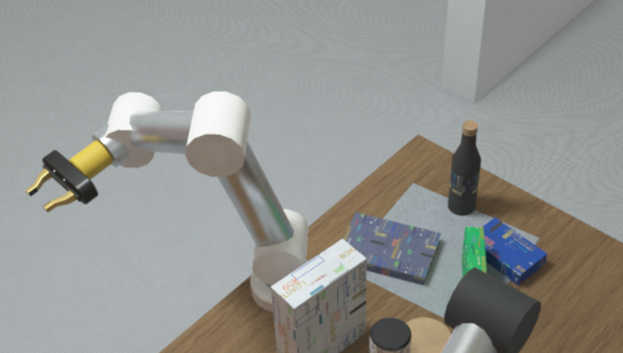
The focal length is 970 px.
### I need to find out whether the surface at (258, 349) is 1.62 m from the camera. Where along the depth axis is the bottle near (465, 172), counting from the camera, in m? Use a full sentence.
Along the camera's viewing axis, the bottle near (465, 172) is 1.98 m out.

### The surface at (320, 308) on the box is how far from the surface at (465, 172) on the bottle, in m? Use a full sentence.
A straight line from the surface at (465, 172) on the bottle to the surface at (320, 308) on the box would be 0.48 m long.

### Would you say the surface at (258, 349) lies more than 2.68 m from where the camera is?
no

